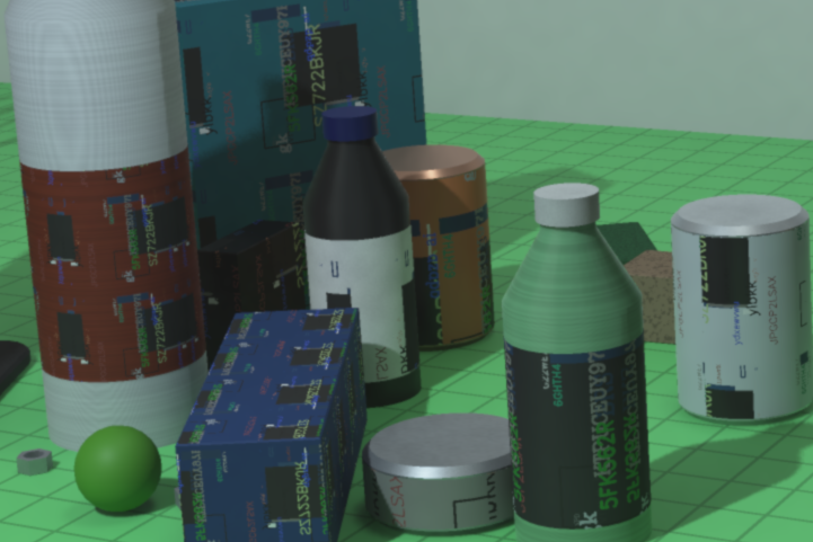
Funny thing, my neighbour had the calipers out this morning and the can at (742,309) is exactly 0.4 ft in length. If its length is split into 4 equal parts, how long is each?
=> That comes to 0.1 ft.
